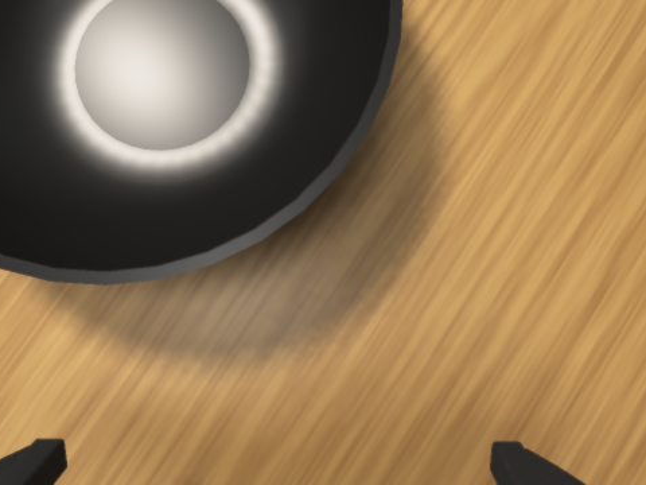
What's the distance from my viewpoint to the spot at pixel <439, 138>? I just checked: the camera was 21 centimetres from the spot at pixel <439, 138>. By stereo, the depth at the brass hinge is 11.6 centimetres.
21 centimetres

